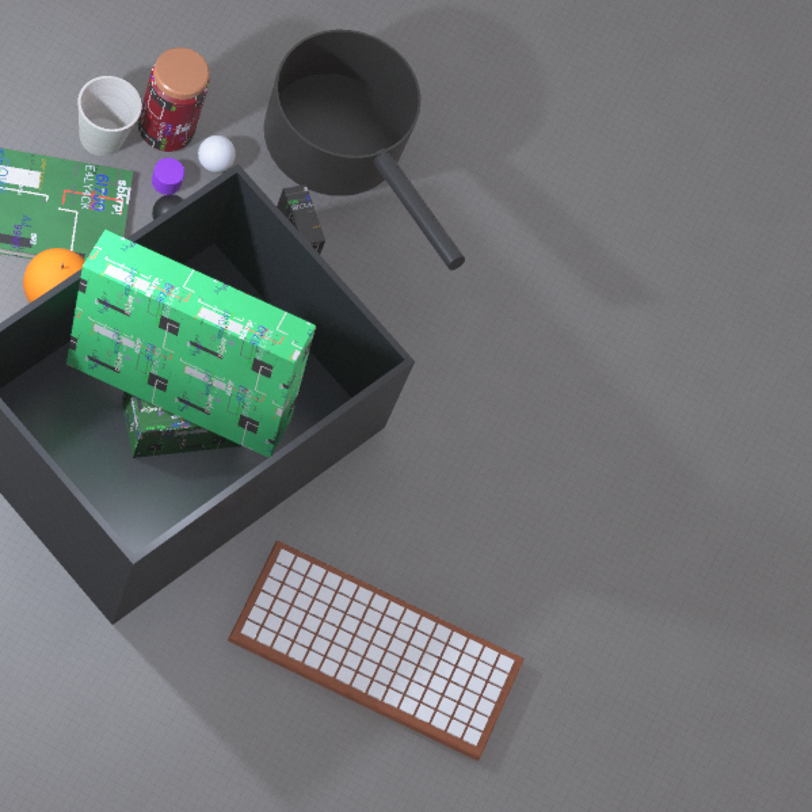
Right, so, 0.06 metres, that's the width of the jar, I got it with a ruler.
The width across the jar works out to 0.06 metres.
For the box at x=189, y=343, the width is 0.24 metres.
